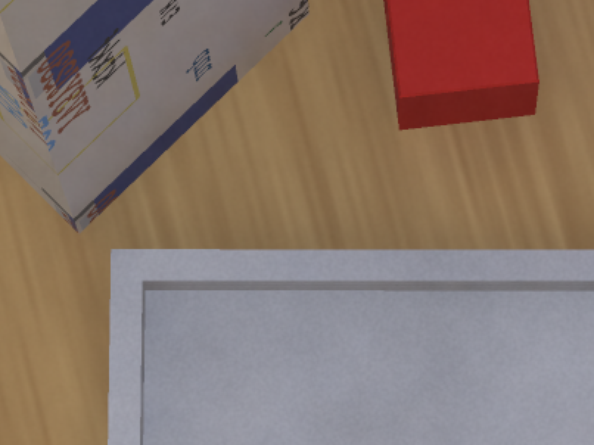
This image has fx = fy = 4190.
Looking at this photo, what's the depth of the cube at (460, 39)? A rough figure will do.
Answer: It's about 30 inches away.
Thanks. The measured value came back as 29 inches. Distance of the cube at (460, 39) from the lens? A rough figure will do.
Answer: According to the information above, 29 inches.
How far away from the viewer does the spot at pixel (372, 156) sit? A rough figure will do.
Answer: Depth: 30 inches.
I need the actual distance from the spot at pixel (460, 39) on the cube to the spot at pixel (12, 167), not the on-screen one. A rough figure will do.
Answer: I get 3 inches.
